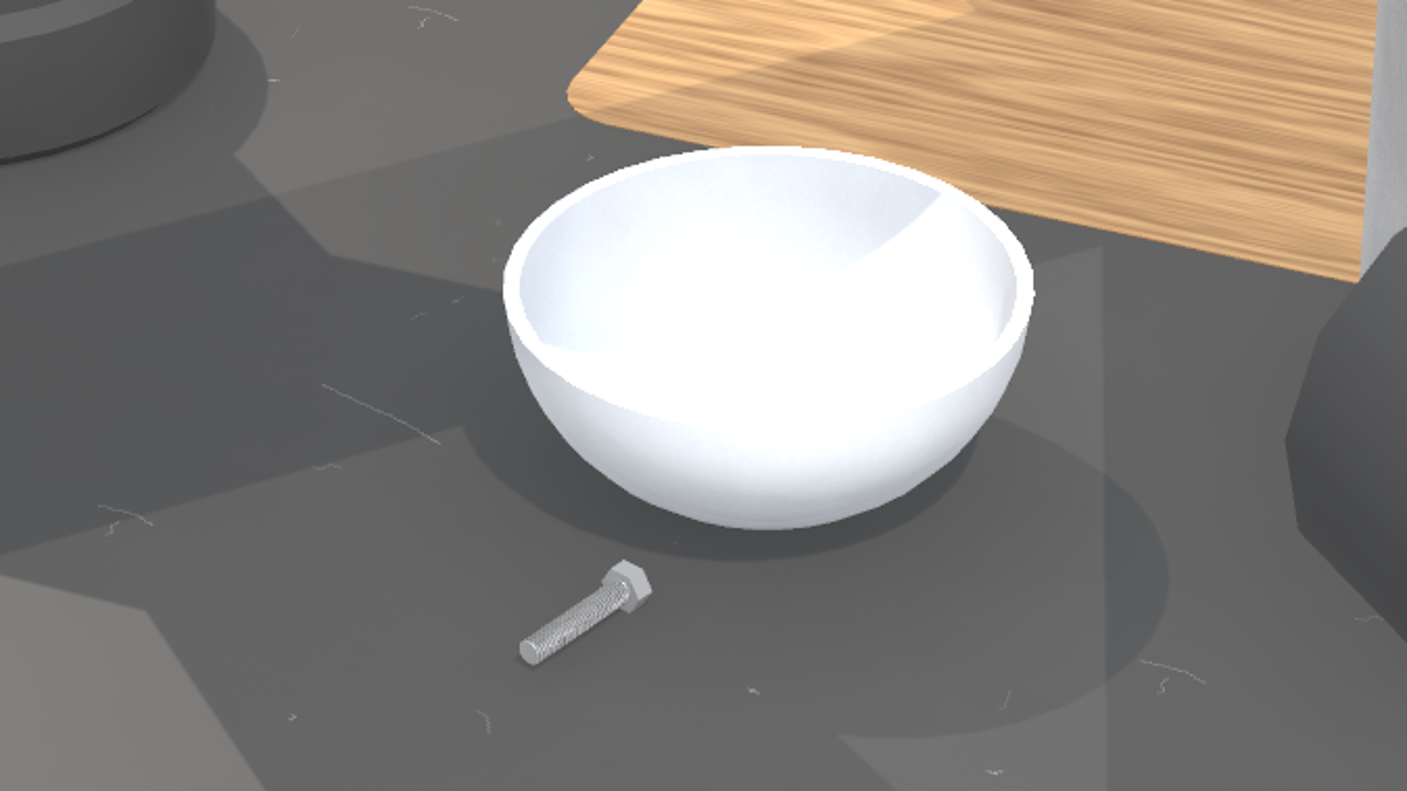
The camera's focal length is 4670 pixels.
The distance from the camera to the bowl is 90.1cm.
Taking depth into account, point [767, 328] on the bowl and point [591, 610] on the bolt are 9.3cm apart.
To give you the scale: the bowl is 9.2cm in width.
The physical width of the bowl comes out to 9.2cm.
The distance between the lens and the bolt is 83.2cm.
